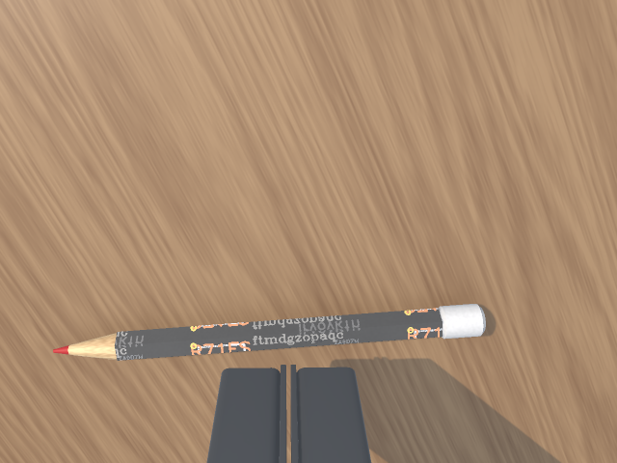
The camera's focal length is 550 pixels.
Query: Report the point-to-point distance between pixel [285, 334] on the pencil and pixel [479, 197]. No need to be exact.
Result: Estimated: 0.06m.
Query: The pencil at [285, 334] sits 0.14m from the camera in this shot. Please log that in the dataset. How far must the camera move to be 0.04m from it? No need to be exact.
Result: That comes to 0.1m.
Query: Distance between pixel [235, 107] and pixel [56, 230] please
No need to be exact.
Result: It comes to 0.06m.
